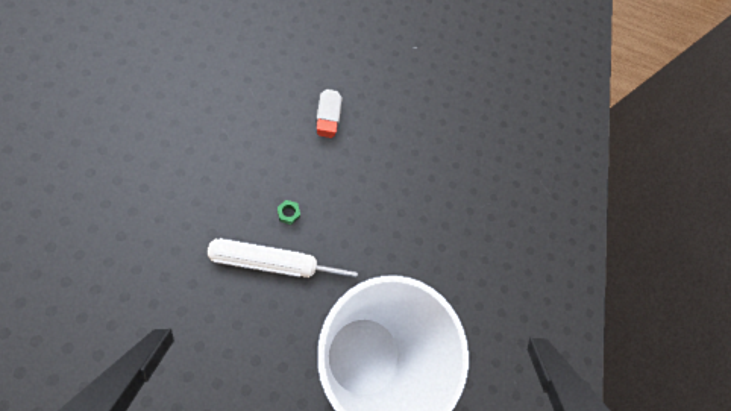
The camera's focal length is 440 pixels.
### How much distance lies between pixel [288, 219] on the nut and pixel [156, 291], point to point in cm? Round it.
Around 10 cm.

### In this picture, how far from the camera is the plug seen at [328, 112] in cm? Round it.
The camera is 37 cm from the plug seen at [328, 112].

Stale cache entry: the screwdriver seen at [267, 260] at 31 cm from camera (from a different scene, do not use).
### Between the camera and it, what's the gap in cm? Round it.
32 cm, roughly.

